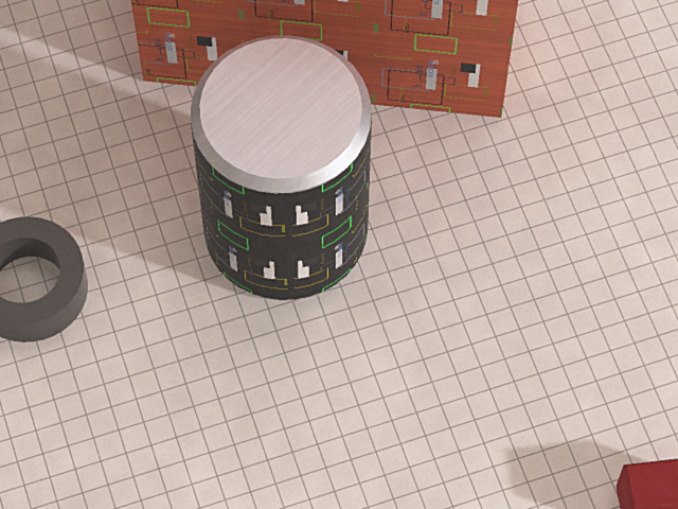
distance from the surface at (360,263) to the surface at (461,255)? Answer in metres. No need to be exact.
The distance is about 0.05 m.
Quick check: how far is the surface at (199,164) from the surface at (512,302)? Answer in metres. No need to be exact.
About 0.16 m apart.
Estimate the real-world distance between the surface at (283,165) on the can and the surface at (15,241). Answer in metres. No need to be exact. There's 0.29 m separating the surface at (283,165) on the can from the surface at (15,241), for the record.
You said it's 0.29 m.
